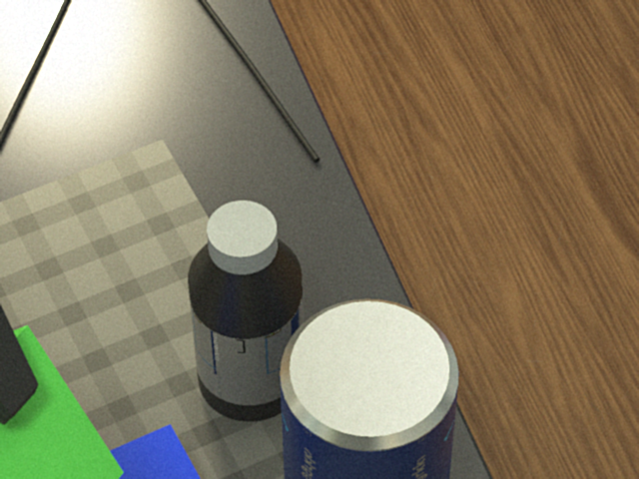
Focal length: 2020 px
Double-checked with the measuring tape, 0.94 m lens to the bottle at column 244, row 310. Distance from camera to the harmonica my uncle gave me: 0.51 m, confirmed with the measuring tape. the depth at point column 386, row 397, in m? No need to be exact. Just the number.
0.88

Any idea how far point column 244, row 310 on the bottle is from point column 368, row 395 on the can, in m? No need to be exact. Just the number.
0.09

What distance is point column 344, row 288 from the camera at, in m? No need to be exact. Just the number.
1.06

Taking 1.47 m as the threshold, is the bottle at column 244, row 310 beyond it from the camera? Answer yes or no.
no

